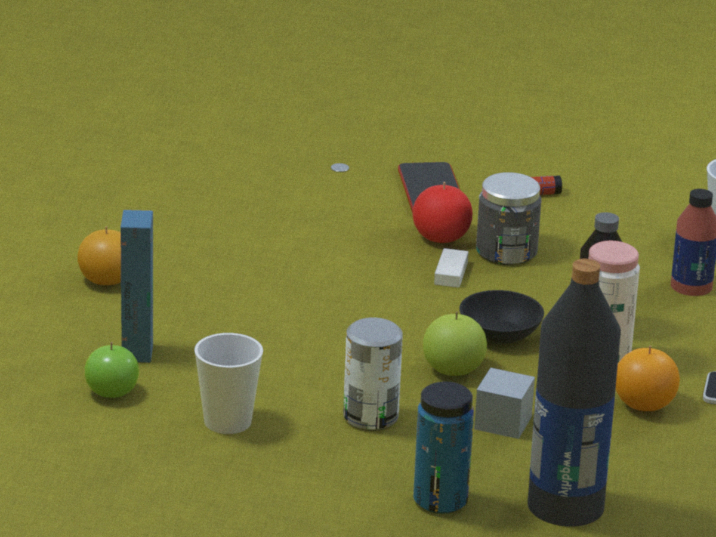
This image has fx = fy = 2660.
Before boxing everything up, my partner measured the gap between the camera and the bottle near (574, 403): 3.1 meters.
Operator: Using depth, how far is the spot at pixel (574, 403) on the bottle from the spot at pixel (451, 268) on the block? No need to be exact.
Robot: 0.6 meters
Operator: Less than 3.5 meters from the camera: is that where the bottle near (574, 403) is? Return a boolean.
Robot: True
